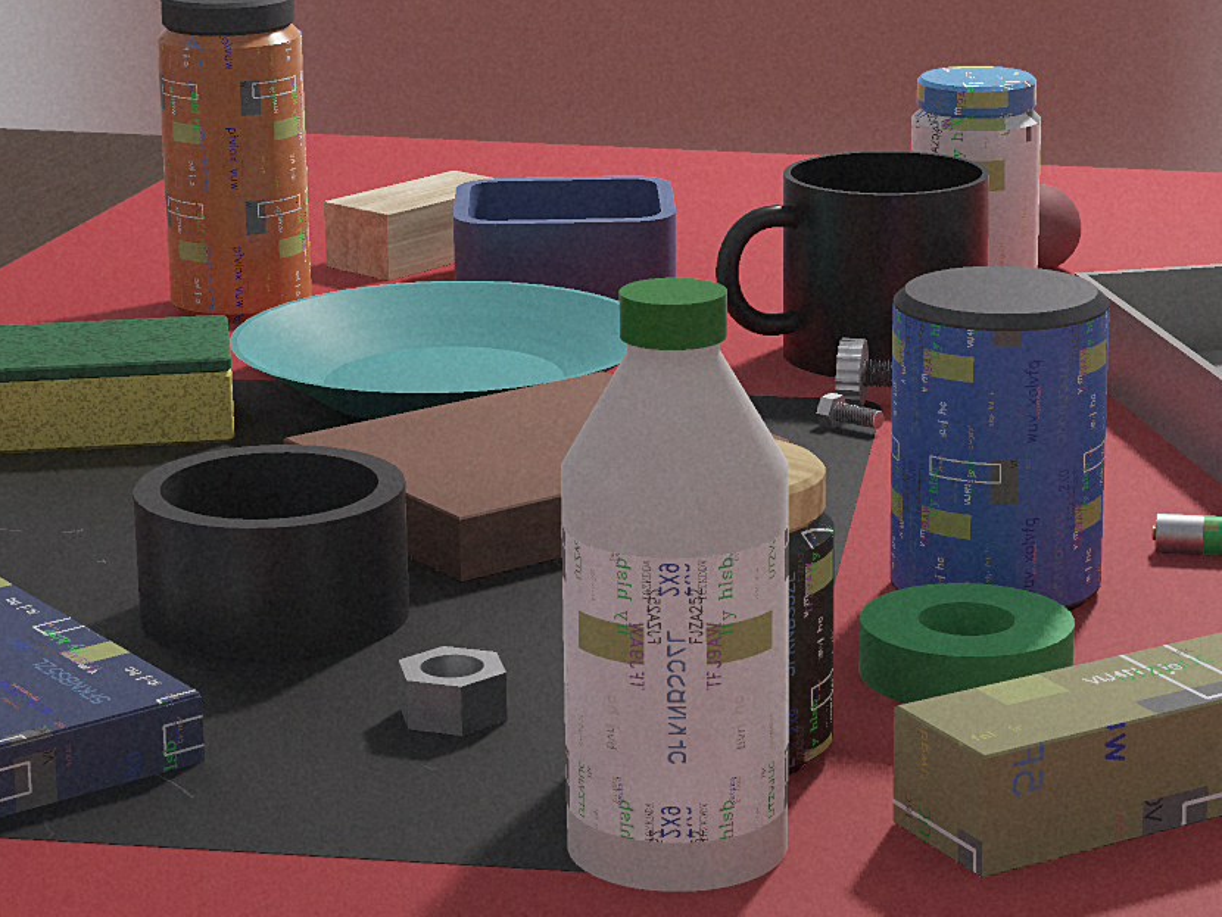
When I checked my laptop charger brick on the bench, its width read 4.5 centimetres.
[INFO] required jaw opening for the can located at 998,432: 7.3 centimetres
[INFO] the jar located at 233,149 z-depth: 150.7 centimetres
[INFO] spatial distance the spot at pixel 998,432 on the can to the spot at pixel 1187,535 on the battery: 11.9 centimetres
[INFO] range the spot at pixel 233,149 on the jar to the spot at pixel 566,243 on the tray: 16.1 centimetres
